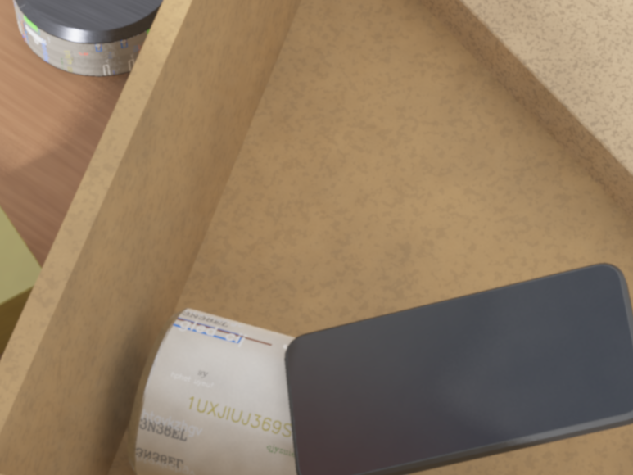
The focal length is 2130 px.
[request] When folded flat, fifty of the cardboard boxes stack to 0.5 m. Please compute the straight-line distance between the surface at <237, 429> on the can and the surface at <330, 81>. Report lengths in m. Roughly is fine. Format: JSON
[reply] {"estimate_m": 0.24}
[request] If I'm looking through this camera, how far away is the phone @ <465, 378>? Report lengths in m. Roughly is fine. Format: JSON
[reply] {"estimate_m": 0.83}
